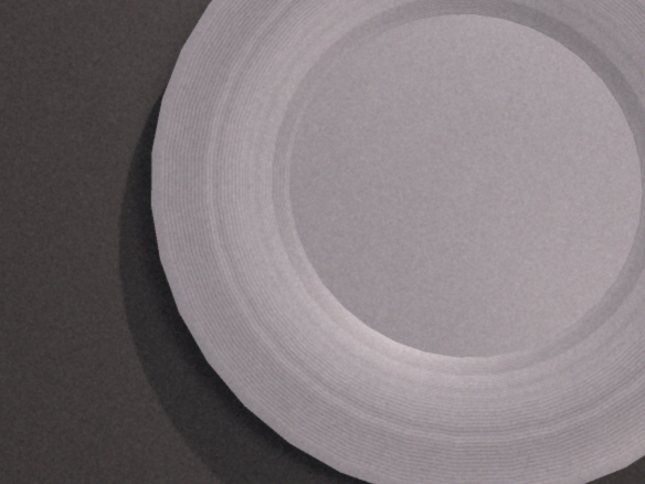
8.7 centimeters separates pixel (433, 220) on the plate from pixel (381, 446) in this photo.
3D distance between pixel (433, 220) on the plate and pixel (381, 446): 8.7 centimeters
